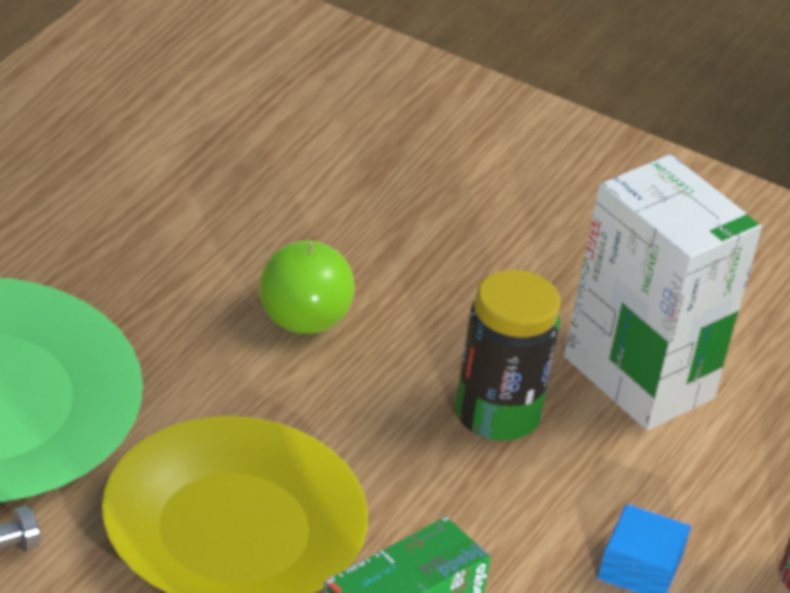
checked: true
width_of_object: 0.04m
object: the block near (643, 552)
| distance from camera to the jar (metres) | 1.33 |
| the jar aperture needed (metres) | 0.05 |
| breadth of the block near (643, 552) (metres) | 0.04 |
